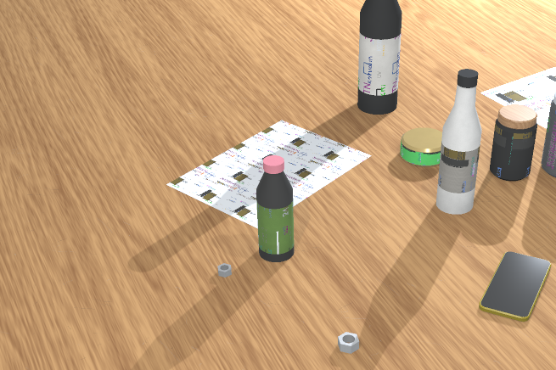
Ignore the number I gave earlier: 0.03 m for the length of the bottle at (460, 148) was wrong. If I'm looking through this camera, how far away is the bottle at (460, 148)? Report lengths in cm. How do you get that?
Actual size ≈ 23.5 cm
Endpoints: (453, 213), (469, 69)
Apparent size = √((469 - 453)² + (213 - 69)²) = 145 px
Focal length ≈ 950 px
Depth = focal length × actual size / apparent size = 950 × 23.5 / 145 = 154.0 cm
